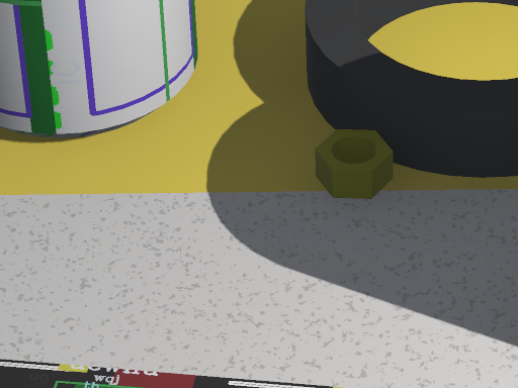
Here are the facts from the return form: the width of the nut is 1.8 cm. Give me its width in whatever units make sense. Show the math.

Real size: about 1.8 cm (your figure)
Answer: 1.8 cm
